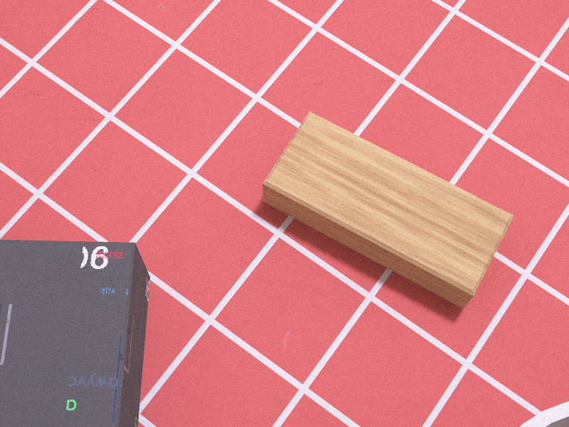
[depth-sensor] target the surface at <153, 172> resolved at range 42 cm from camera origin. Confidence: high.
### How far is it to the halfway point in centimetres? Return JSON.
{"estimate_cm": 21}

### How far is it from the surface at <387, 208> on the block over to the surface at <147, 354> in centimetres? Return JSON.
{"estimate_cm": 12.8}

